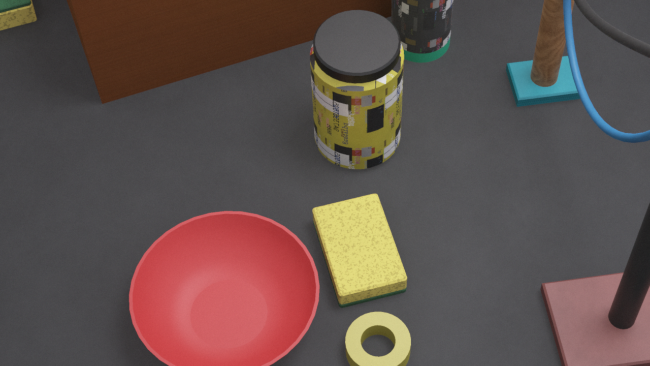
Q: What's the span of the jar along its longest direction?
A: Around 16.6 centimeters
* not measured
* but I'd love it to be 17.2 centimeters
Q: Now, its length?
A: Around 16.6 centimeters
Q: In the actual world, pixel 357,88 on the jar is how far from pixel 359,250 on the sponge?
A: Around 15.4 centimeters
